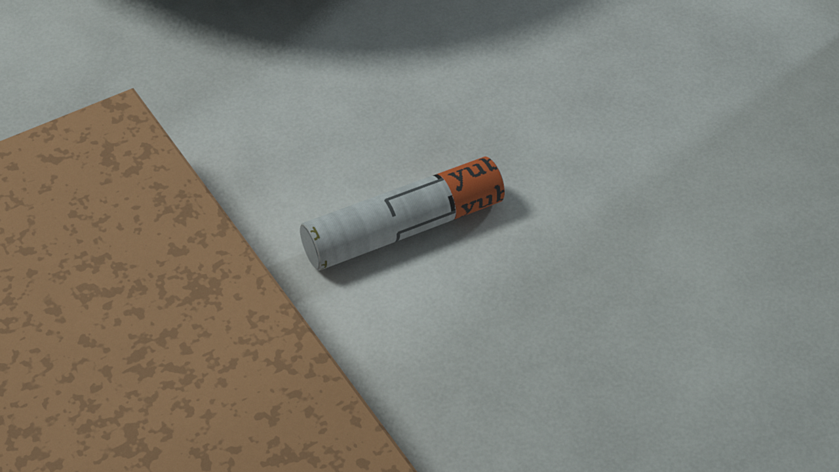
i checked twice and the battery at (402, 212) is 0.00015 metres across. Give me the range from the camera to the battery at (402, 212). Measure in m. ~0.296 metres
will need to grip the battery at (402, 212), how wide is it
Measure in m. I think there's been a mix-up: it looks like 0.01 metres, not 0.00015 metres.
